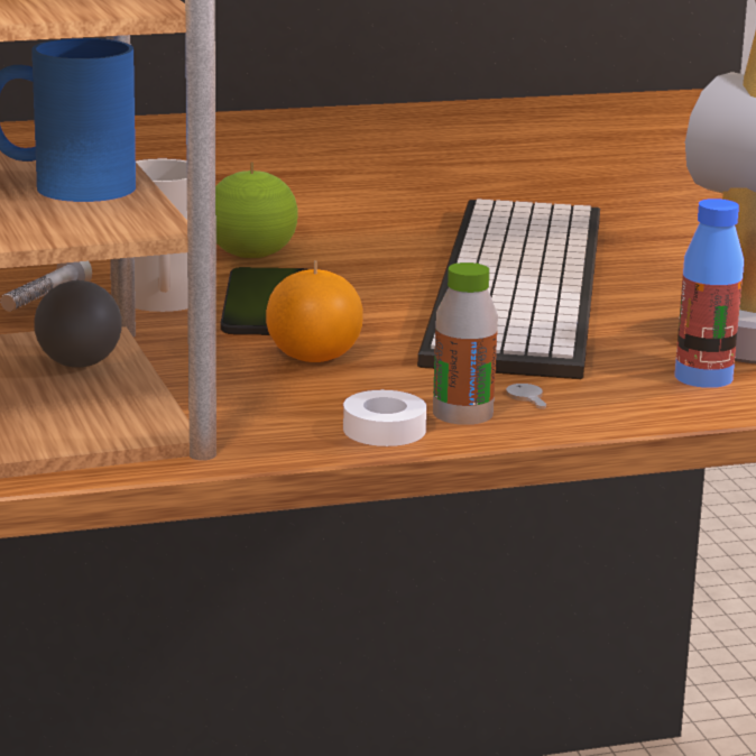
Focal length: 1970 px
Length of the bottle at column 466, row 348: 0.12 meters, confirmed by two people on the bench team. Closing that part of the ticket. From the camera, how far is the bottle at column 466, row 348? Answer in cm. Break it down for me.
Actual size = 12.0 cm (as stated)
Opposite edges: (462, 424), (469, 263)
Size in the image = sqrt((469 - 462)^2 + (424 - 263)^2) = 161 px
Distance from the camera = focal length * actual size / size in the image = 1970 * 12.0 / 161 = 146.8 cm
